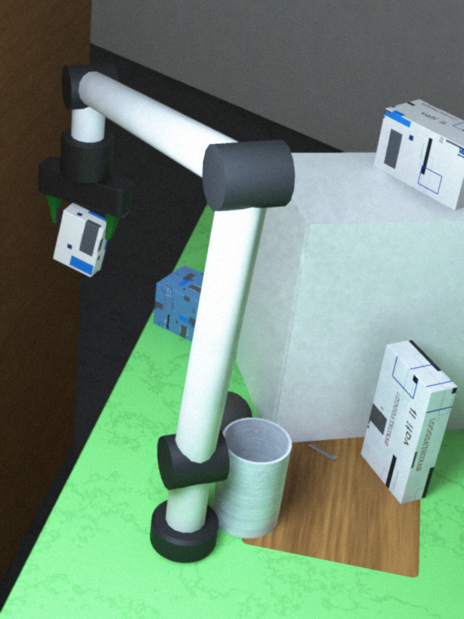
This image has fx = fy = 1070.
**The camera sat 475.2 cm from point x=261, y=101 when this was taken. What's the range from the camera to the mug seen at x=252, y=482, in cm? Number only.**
130.1

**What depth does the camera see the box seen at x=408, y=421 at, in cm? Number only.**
138.8

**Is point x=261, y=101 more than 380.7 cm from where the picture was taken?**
Yes

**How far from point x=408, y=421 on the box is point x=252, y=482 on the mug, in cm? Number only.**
23.1

